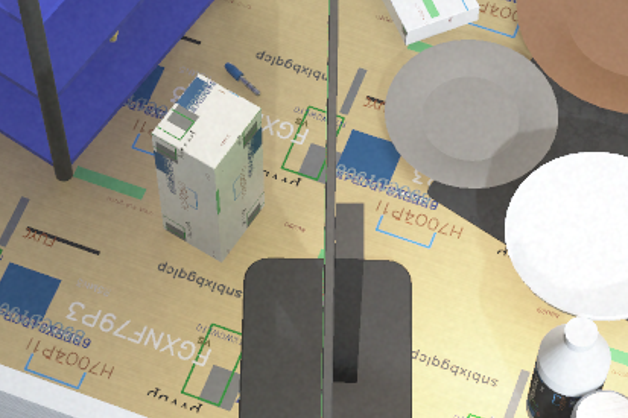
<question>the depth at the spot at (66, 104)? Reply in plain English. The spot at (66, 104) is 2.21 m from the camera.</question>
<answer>The range from the camera to the spot at (66, 104) is 2.21 m.</answer>
